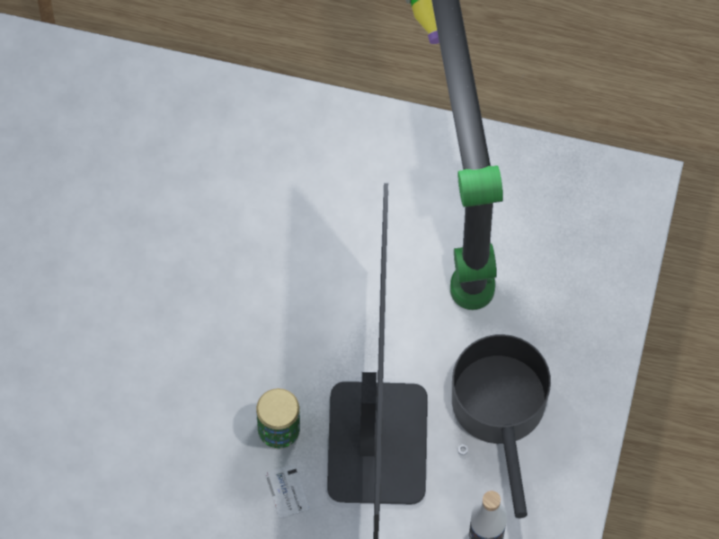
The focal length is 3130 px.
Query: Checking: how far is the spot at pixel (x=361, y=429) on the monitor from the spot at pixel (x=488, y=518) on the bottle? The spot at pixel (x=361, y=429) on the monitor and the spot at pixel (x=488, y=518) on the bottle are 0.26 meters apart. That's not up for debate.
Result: 0.26 meters
